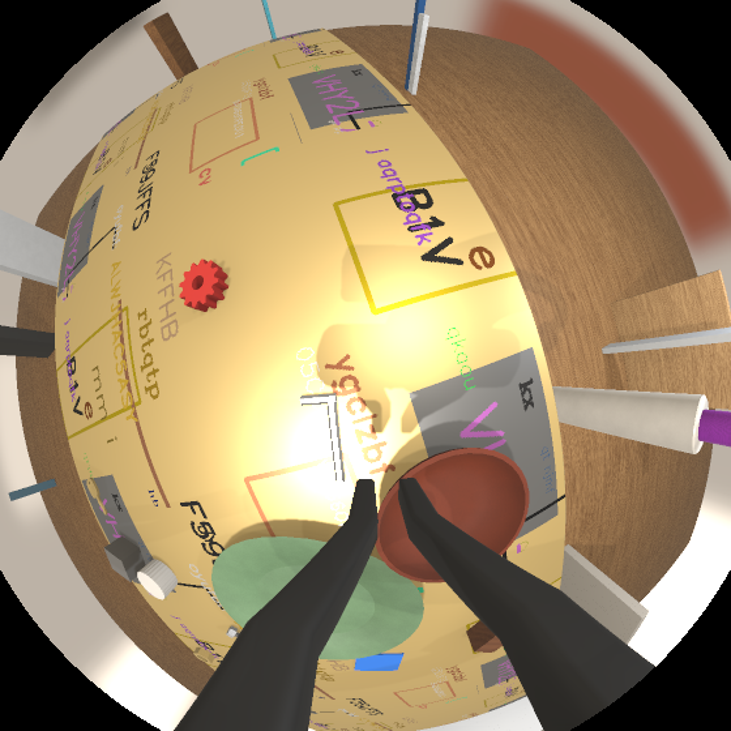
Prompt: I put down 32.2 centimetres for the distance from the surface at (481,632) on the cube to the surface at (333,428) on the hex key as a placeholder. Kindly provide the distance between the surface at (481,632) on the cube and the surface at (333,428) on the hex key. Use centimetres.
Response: 25.4

